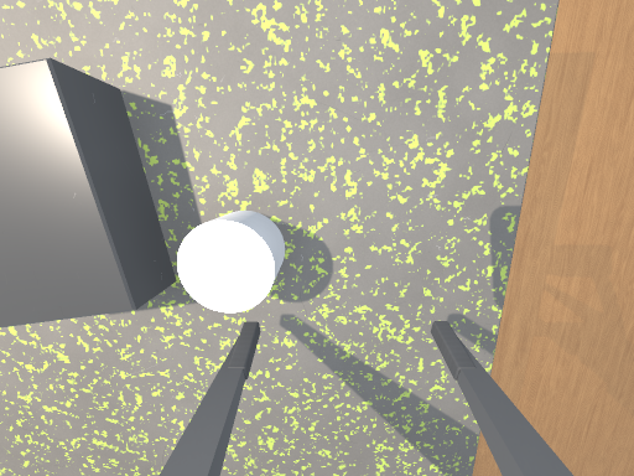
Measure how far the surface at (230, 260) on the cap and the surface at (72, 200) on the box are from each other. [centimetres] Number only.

5.7

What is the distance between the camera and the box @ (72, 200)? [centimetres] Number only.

8.6

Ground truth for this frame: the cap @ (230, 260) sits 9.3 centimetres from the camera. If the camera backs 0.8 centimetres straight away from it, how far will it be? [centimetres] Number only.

10.1

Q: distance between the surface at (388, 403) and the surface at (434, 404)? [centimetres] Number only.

2.6

